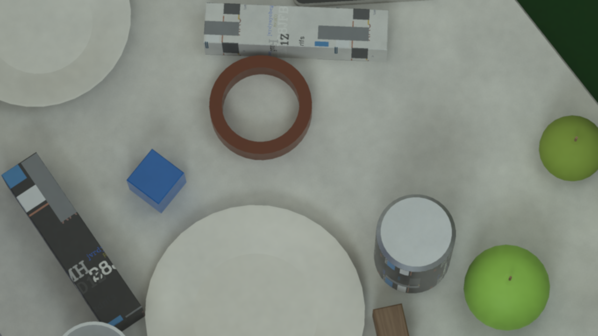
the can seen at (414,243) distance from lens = 2.12 m
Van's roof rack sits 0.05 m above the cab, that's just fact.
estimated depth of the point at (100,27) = 2.28 m
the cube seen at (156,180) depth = 2.21 m
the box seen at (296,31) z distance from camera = 2.25 m
